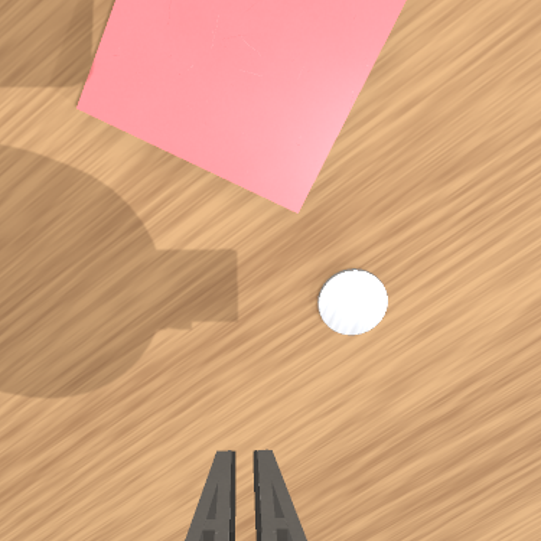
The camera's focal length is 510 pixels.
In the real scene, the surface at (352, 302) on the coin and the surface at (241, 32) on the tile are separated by 9 centimetres, point to point.
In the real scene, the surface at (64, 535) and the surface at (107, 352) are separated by 8 centimetres, point to point.
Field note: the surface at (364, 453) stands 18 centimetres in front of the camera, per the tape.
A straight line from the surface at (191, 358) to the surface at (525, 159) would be 12 centimetres long.
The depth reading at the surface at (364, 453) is 18 centimetres.
